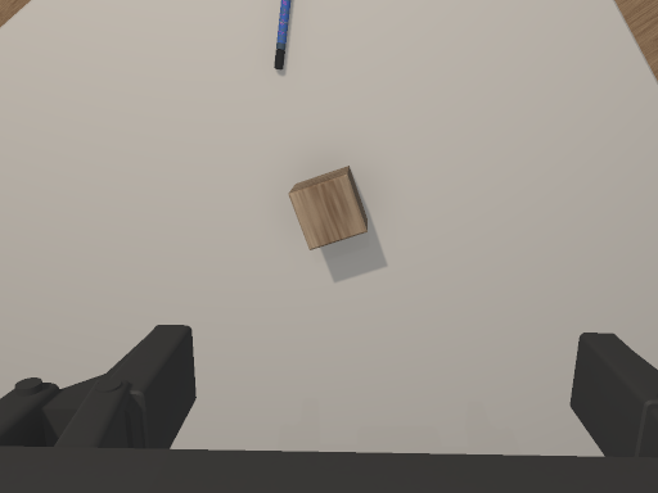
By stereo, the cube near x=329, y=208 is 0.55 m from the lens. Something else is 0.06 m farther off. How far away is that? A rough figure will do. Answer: 0.61 m
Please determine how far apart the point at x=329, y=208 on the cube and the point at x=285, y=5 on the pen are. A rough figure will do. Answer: around 0.21 m
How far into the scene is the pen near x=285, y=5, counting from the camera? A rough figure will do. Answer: around 0.55 m
